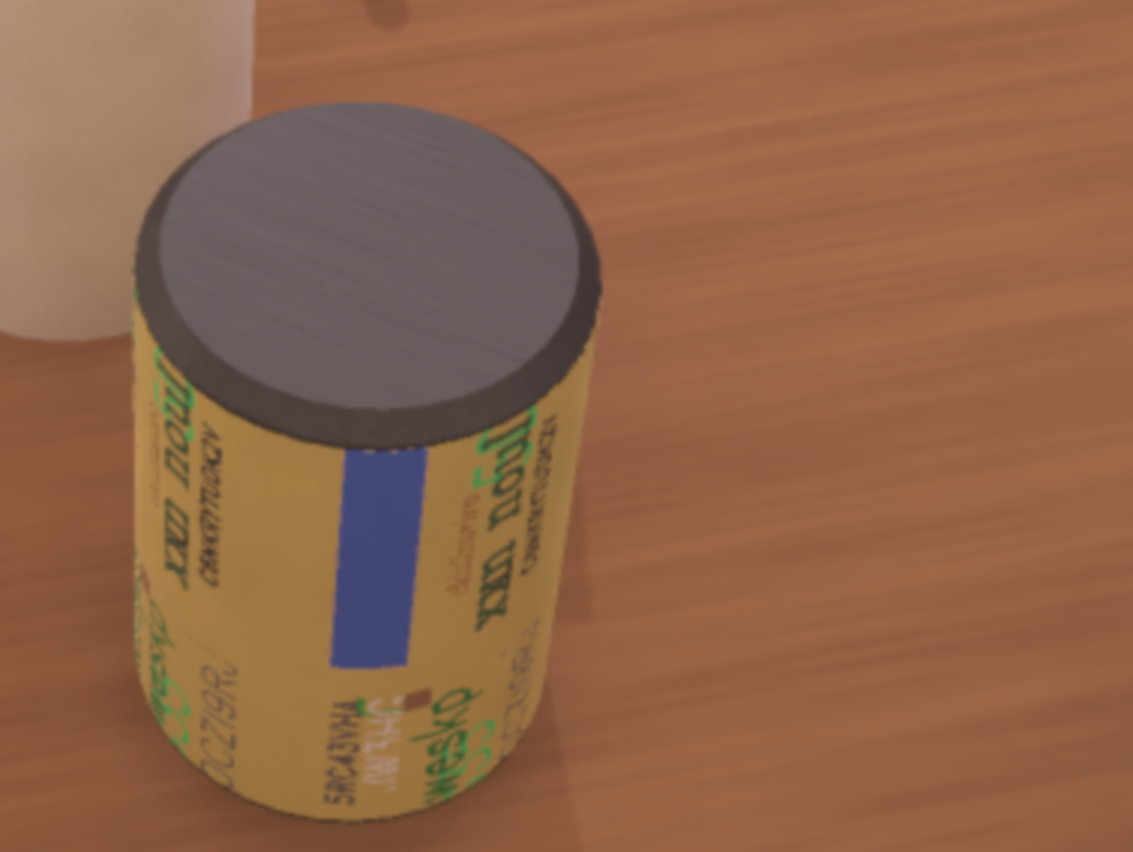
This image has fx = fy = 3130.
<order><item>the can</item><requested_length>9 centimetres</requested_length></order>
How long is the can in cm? 12.5
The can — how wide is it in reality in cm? 7.1
